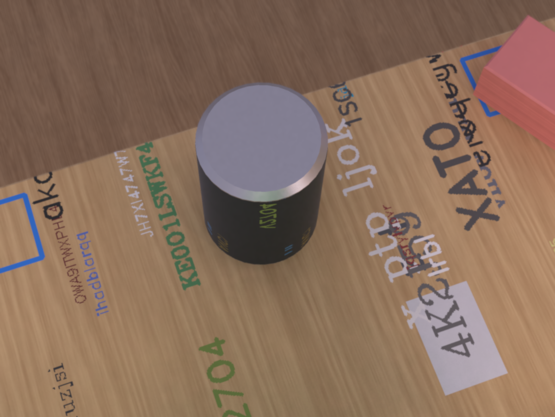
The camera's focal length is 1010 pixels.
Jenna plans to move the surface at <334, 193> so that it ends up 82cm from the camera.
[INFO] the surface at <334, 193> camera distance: 66.8cm.
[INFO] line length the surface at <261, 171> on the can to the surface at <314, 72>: 111.6cm.
